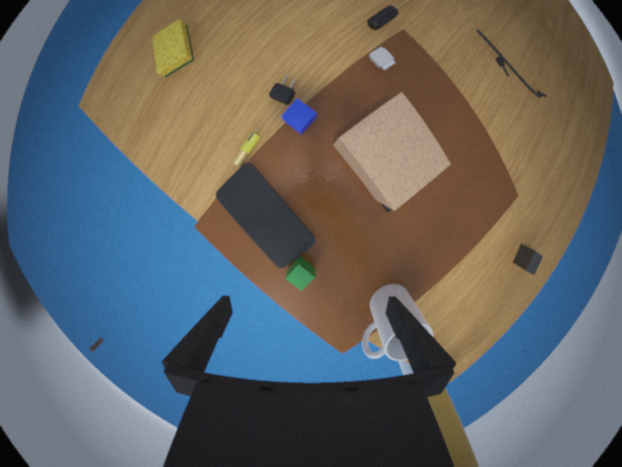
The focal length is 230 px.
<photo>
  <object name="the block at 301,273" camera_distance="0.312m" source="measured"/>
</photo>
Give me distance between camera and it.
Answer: 0.312m
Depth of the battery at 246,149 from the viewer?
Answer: approx. 0.282m
